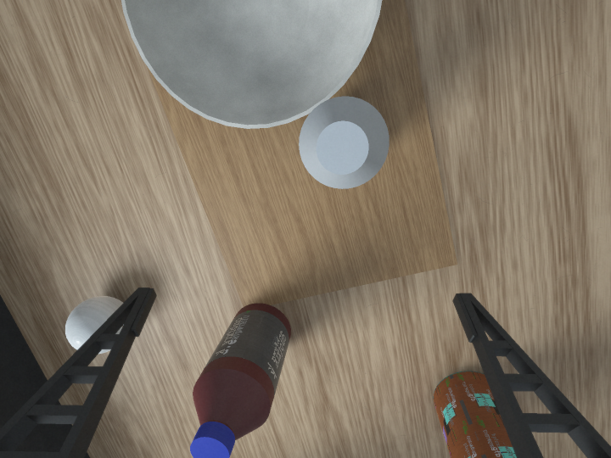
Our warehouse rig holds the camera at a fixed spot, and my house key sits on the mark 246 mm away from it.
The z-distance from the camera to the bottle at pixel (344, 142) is 187 mm.
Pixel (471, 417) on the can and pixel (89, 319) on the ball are 396 mm apart.
